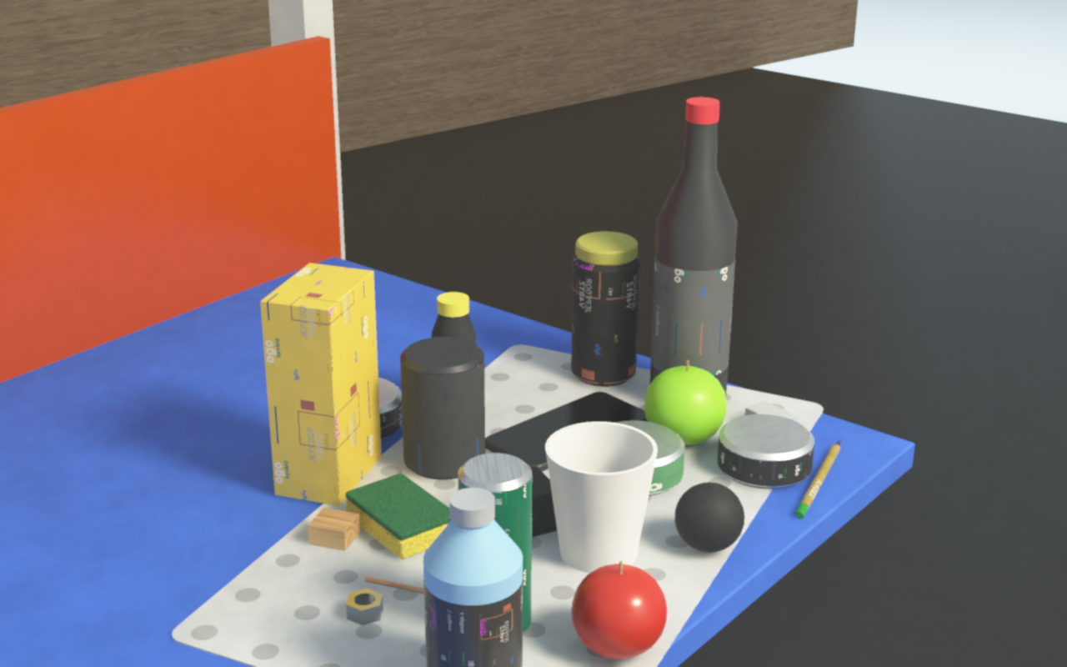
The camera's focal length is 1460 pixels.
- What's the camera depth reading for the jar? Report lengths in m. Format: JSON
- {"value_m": 1.437}
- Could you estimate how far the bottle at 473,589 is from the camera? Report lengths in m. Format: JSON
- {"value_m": 0.962}
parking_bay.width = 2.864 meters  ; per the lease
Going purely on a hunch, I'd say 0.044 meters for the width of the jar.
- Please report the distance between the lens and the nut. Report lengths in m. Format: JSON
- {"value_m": 1.098}
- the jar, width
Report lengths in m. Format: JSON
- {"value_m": 0.065}
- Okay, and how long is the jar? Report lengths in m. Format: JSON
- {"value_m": 0.154}
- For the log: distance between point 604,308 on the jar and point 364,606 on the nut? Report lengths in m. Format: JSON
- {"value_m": 0.454}
